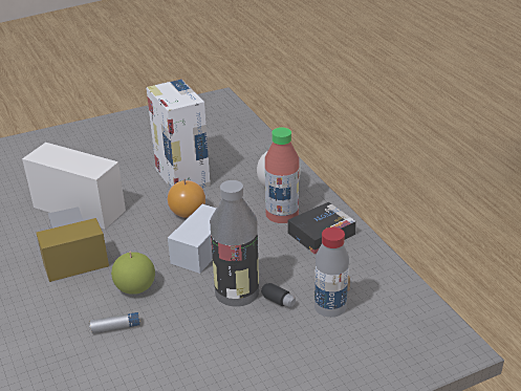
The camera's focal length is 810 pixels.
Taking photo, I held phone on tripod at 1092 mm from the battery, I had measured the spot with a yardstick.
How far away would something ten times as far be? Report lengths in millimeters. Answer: 10920 mm
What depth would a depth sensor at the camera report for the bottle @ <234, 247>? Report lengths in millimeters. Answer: 1080 mm
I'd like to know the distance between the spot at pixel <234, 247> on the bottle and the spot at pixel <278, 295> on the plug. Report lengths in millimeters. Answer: 102 mm
